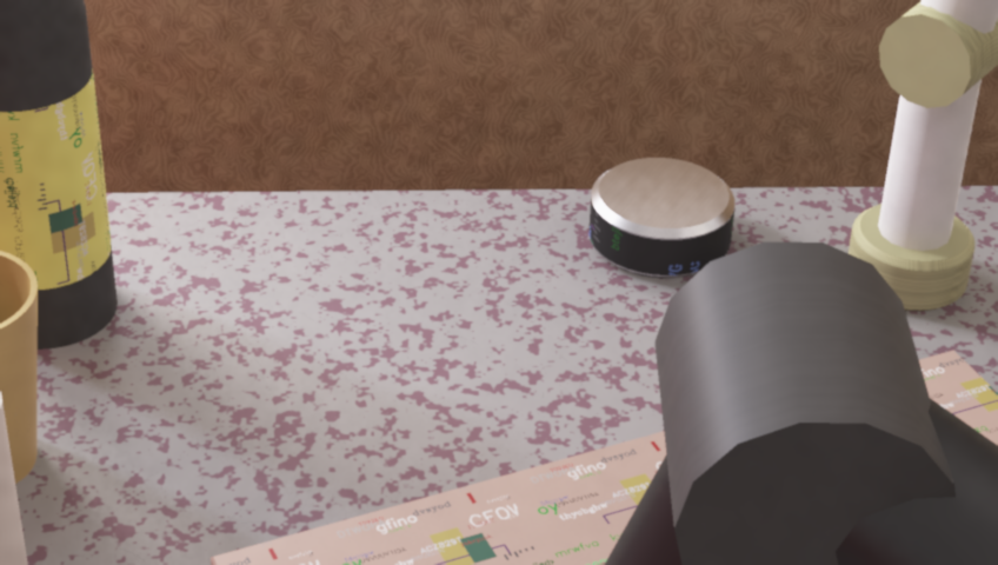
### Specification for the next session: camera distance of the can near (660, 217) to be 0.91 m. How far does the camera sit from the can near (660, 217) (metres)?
1.124 m

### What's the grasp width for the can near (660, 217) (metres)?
0.083 m

